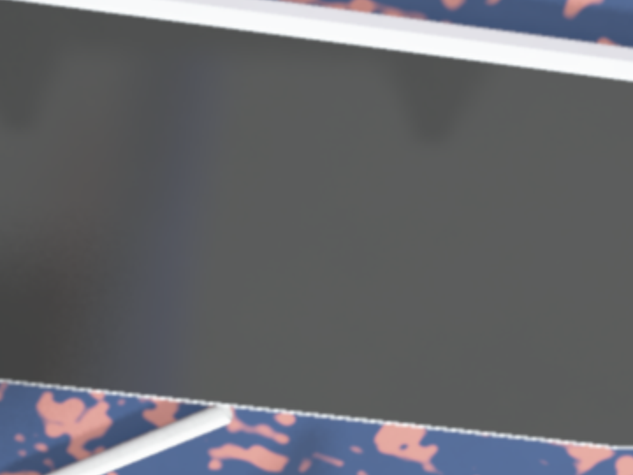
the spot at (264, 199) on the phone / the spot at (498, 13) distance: 4.3 centimeters
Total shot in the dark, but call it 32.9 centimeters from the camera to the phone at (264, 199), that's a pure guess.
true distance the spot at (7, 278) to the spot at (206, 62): 5 centimeters
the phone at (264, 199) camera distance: 15.3 centimeters
